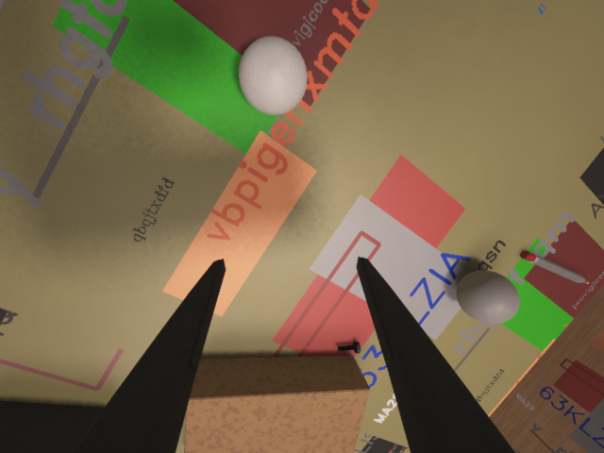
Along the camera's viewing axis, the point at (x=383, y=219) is 20 centimetres out.
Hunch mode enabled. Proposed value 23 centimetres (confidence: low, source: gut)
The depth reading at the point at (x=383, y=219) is 20 centimetres.
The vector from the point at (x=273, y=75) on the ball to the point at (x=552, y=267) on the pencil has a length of 29.4 centimetres.
